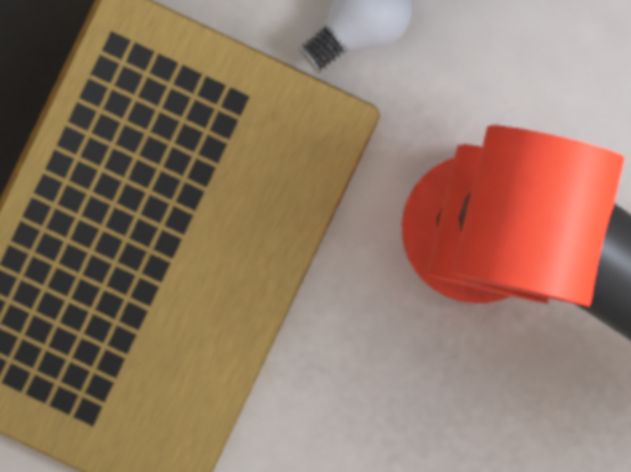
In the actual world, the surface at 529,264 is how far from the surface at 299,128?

0.4 m

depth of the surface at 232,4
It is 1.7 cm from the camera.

Roughly 1.7 m. The 1.7 cm figure must have the wrong number or unit.

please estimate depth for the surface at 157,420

1.7 m

